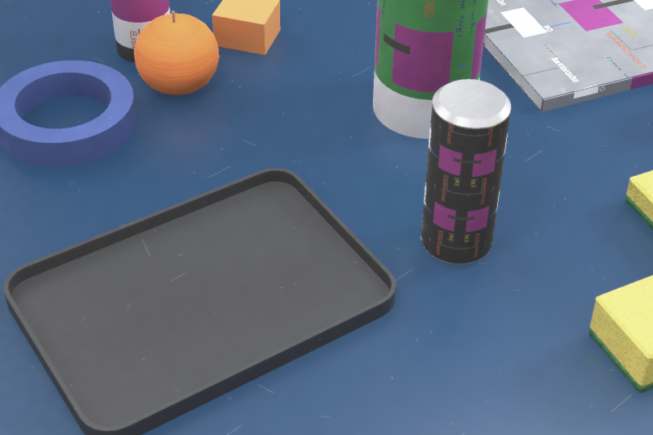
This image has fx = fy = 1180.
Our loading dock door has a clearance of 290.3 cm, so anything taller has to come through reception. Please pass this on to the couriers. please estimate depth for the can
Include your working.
Actual size ≈ 5.1 cm
Edge pixels: (427, 167), (500, 176)
Size in the image = √((500 - 427)² + (176 - 167)²) = 74 px
Distance from the camera = focal length · actual size / size in the image = 1180 · 5.1 / 74 = 81.3 cm
